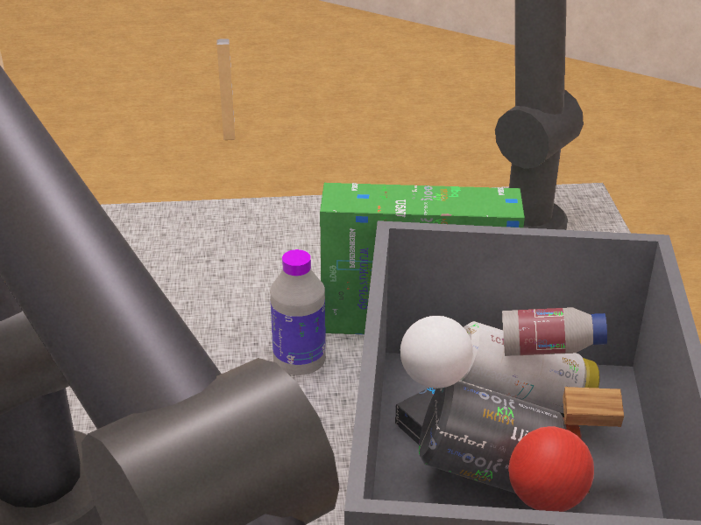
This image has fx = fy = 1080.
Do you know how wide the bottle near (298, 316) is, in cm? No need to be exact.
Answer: 6
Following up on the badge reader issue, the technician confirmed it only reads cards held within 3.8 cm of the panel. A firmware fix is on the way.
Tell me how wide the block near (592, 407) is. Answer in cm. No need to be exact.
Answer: 4
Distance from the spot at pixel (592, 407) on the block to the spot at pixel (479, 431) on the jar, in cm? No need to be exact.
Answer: 11
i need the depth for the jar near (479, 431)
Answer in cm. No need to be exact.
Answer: 98
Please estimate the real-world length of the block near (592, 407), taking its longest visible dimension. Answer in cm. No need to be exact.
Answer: 5
